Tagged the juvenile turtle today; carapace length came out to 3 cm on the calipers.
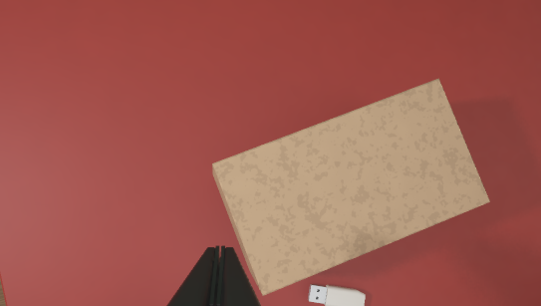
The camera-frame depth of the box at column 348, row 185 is 24 cm.
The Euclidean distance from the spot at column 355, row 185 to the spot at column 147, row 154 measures 15 cm.
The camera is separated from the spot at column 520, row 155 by 35 cm.
